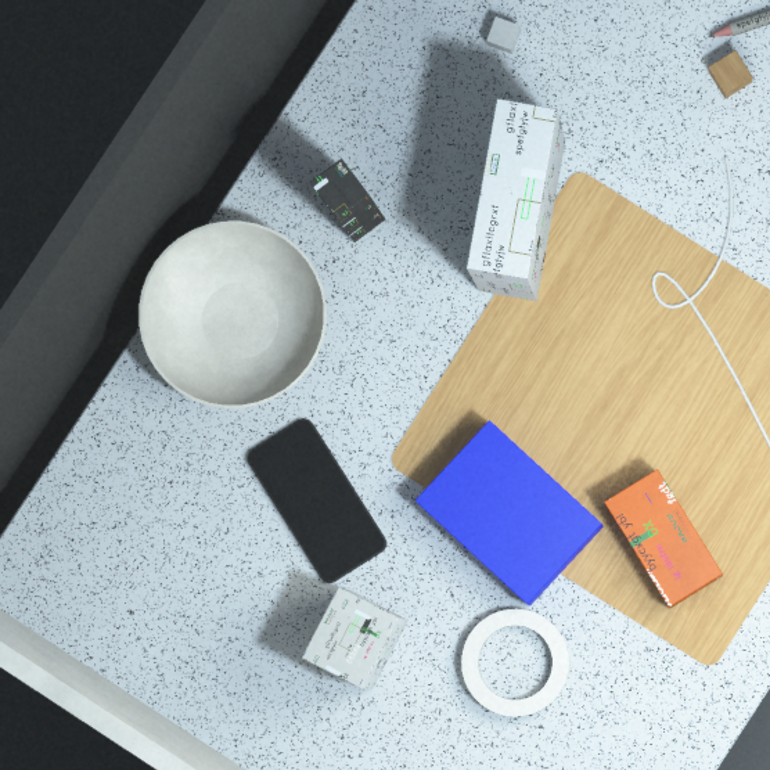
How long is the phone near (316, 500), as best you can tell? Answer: 0.16 m.
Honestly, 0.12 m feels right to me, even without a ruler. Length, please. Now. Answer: 0.16 m.
